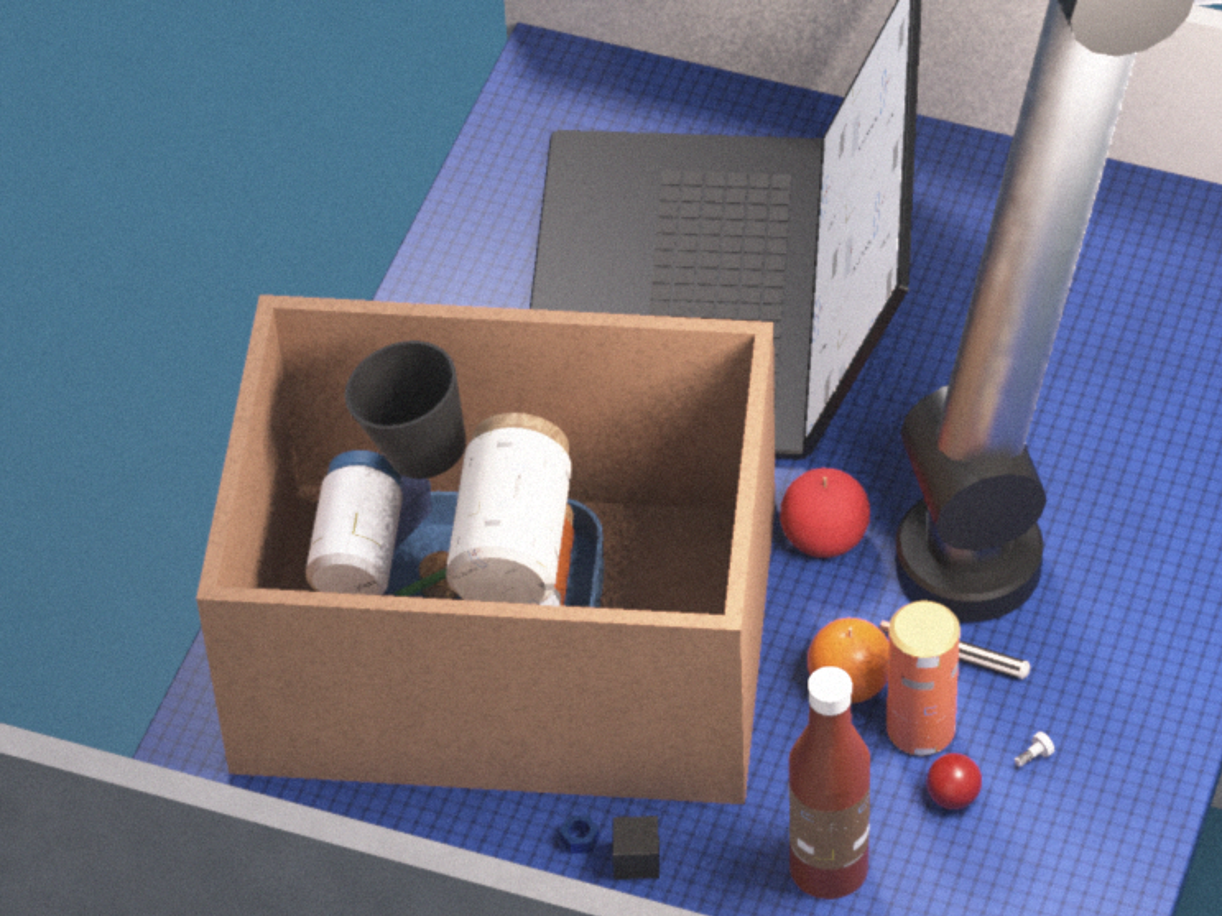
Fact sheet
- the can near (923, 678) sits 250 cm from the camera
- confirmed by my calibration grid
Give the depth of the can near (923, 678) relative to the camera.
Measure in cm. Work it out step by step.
Distance ≈ 250.0 cm (given)
No estimate is needed, so the answer is 250.0 cm.
